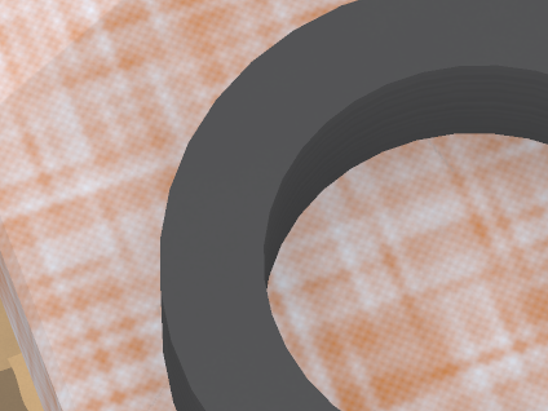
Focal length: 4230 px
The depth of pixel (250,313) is 70.9 cm.
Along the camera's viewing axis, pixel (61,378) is 73 cm out.
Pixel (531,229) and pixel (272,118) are 5.2 cm apart.
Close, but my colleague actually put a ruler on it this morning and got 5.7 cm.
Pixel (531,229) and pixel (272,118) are 5.7 cm apart.
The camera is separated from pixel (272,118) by 79 cm.
